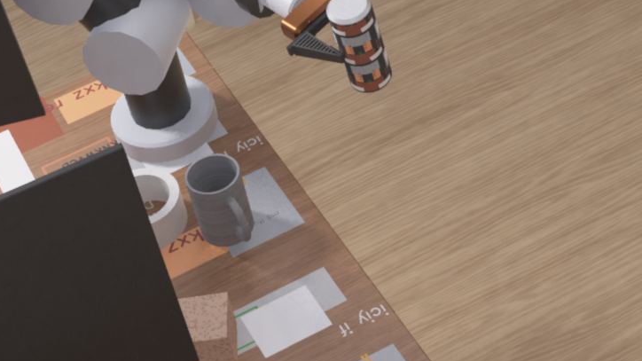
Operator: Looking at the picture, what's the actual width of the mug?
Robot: Approximately 0.2 ft.
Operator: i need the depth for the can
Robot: Approximately 5.5 ft.
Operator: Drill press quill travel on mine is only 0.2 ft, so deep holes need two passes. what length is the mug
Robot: Approximately 0.4 ft.
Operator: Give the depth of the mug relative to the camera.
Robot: Approximately 5.6 ft.
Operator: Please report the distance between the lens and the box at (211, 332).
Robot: Approximately 5.2 ft.
